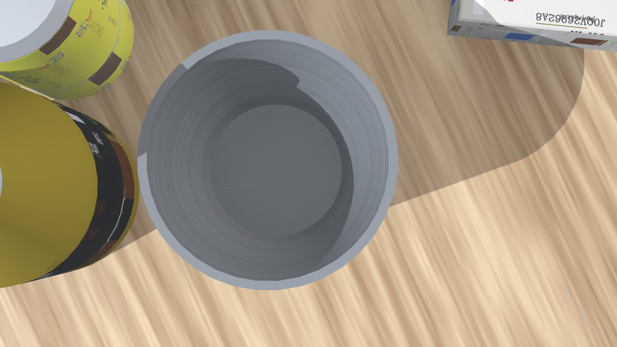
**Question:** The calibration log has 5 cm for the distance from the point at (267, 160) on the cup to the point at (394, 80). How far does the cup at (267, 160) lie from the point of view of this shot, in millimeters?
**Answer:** Around 421 millimetres

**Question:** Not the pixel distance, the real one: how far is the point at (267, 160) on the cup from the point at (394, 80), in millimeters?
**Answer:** 50 millimetres

